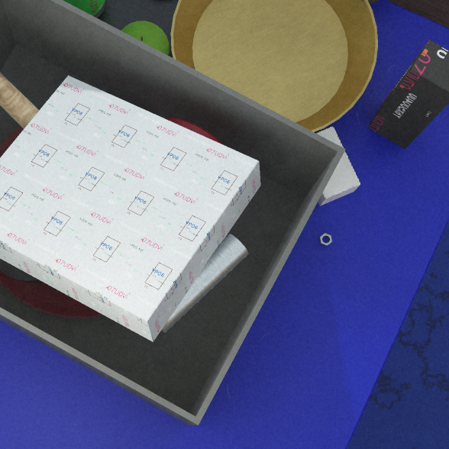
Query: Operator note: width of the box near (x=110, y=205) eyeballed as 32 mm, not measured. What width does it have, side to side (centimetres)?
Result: 23
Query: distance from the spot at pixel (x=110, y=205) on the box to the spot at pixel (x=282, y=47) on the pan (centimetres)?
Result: 38.6
